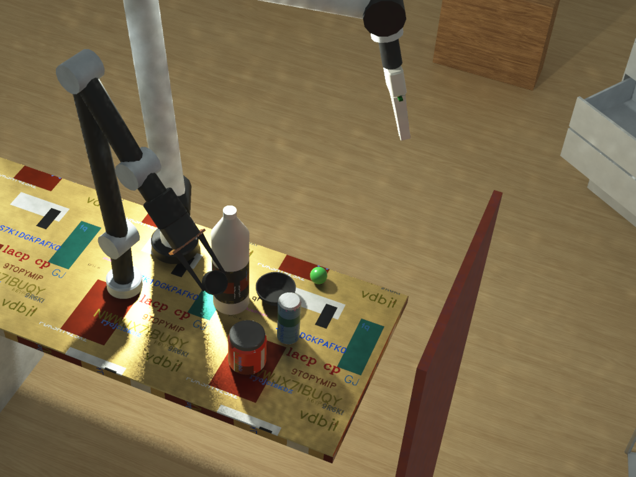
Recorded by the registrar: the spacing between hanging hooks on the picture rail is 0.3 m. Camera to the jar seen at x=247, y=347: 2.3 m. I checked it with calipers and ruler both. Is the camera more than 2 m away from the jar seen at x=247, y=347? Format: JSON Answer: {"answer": true}
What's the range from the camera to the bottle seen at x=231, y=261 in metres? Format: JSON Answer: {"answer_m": 2.4}
